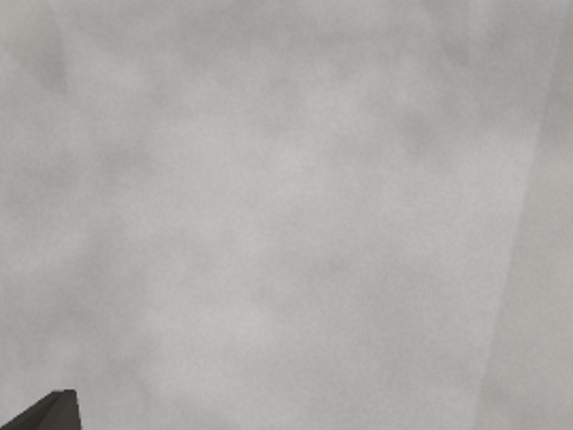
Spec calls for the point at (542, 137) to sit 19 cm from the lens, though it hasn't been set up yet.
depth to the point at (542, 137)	15.8 cm
